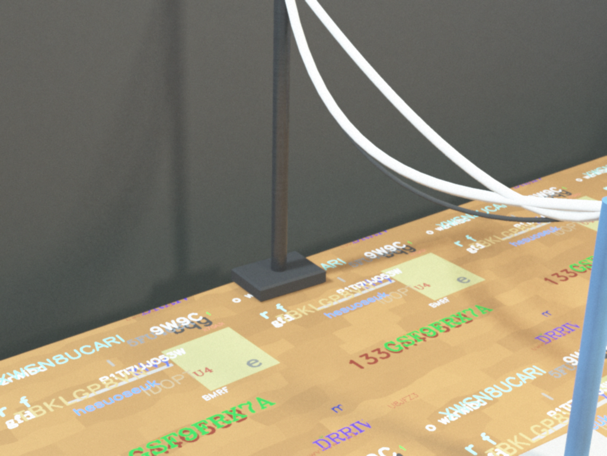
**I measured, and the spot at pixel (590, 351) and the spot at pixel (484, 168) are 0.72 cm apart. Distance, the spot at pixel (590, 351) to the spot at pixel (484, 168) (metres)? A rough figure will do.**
0.72 cm can't be right. It looks like about 0.72 metres.

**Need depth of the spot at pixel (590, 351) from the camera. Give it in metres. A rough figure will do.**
0.69 metres

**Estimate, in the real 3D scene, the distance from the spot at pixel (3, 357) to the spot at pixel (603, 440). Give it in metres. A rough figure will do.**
0.56 metres

